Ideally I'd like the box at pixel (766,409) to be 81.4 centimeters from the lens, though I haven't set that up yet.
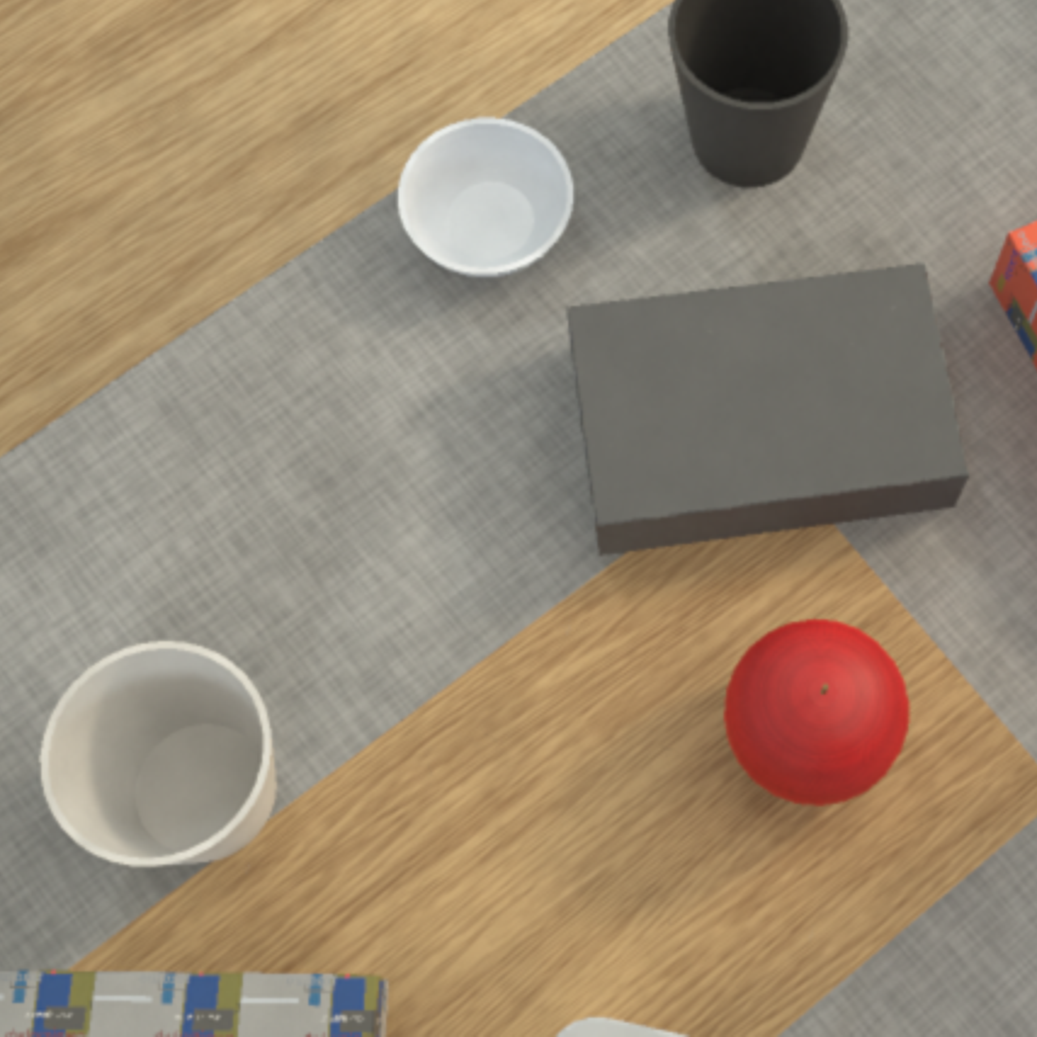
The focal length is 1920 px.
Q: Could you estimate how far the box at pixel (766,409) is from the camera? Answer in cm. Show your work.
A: True size ~ 11.5 cm
Opposite edges: (752, 284), (785, 527)
Size in the image = sqrt((785 - 752)**2 + (527 - 284)**2) = 245 px
Distance = focal length * true size / size in the image = 1920 * 11.5 / 245 = 90.1 cm
